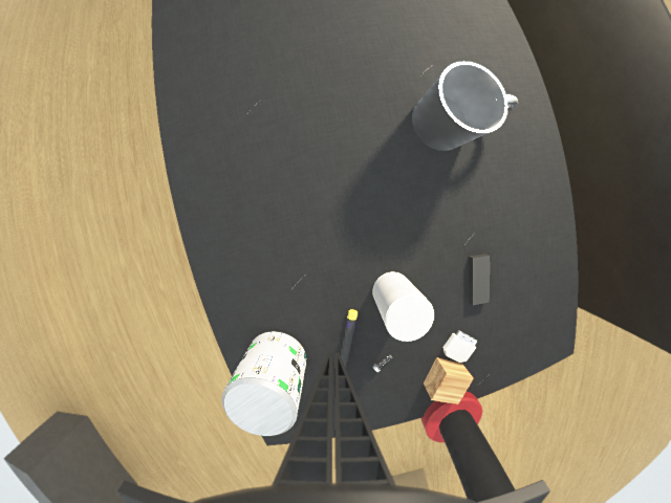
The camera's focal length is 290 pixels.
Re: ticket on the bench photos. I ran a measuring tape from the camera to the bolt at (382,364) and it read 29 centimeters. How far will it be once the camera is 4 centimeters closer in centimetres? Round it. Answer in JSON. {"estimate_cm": 25}
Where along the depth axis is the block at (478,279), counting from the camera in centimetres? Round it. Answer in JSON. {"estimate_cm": 27}
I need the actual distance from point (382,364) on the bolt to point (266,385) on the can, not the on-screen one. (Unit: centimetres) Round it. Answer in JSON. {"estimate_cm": 14}
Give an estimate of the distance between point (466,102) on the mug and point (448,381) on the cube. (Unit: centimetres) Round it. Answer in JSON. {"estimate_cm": 28}
